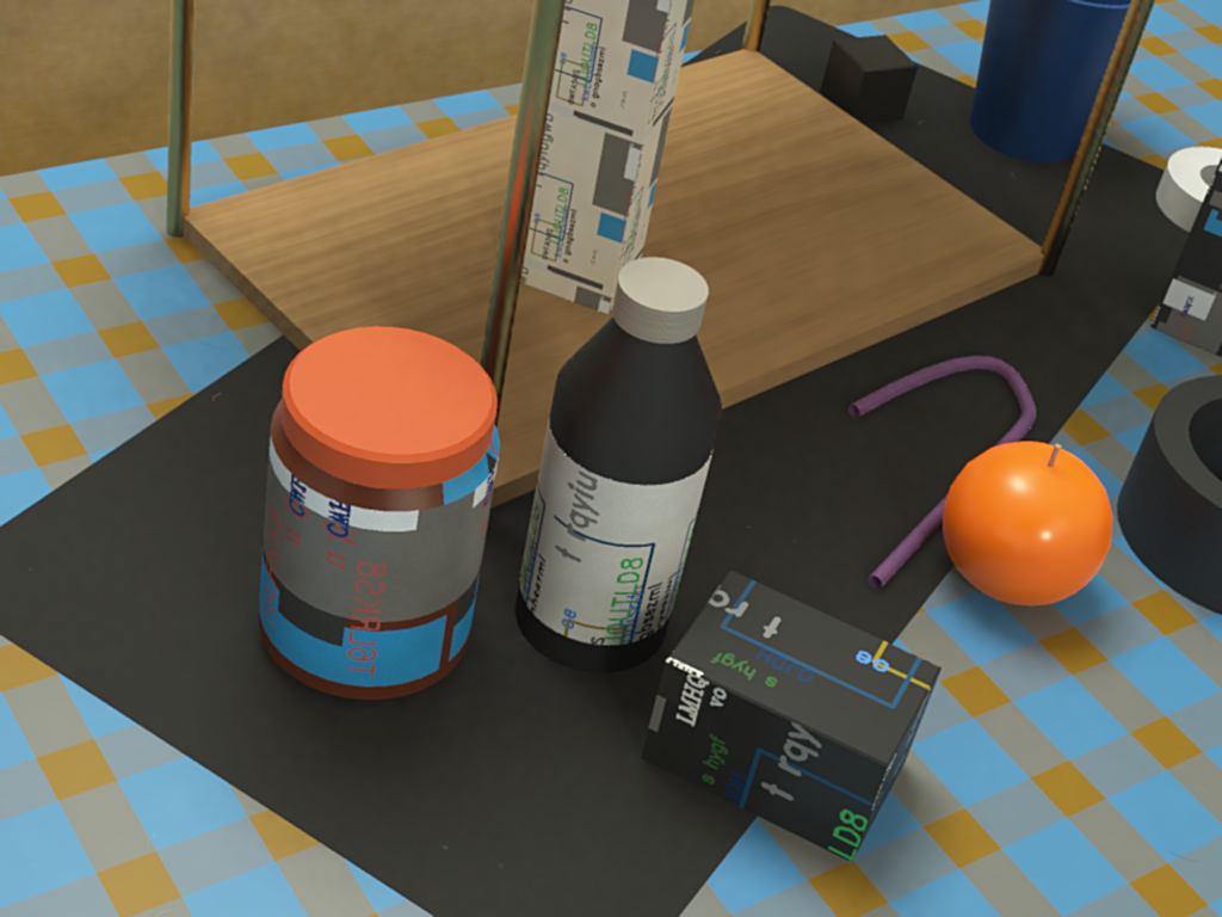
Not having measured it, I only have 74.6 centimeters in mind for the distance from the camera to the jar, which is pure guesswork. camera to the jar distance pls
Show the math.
Physical size ~ 12.9 cm
Edges: (356, 697), (397, 328)
Apparent size = sqrt((397 - 356)**2 + (697 - 328)**2) = 371 px
Focal length ~ 1970 px
Depth = focal length * physical size / apparent size = 1970 * 12.9 / 371 = 68.5 cm
